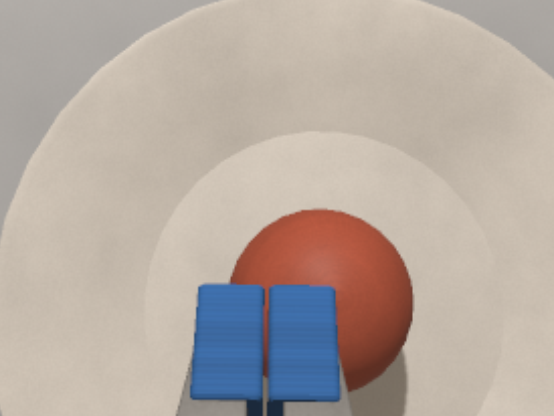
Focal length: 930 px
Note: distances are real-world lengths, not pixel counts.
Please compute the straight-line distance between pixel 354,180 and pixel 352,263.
~6.3 cm
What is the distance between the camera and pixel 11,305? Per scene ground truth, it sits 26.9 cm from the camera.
26.9 cm
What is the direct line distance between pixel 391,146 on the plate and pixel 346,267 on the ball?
~7.5 cm
